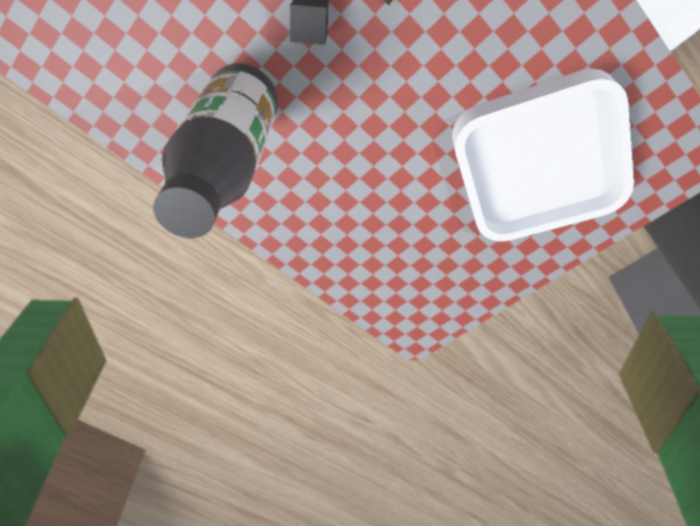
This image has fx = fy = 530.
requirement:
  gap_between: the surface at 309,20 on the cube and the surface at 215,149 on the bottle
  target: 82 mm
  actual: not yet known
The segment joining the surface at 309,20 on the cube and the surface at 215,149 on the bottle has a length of 107 mm.
